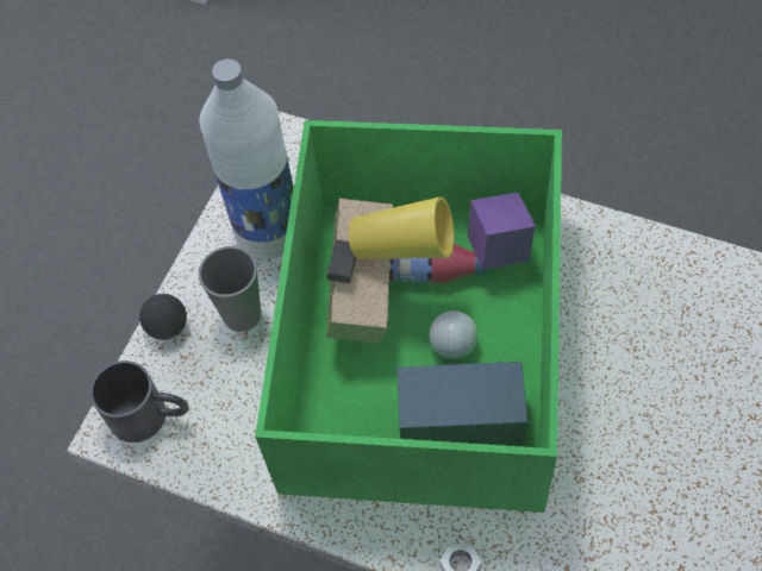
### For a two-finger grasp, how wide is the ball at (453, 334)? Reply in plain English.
It's about 0.2 feet across.

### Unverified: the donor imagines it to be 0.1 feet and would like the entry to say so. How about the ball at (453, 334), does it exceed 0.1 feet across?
Yes

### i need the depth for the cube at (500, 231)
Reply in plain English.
Depth: 4.3 feet.

